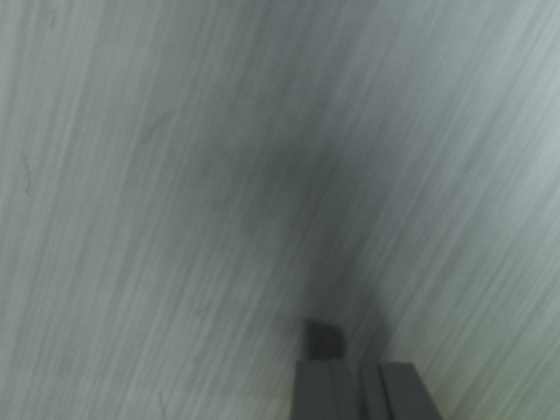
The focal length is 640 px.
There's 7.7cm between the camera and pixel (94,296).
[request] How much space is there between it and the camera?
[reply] 7.7cm.
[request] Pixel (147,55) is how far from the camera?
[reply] 6.6cm.
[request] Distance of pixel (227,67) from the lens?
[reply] 6.7cm.
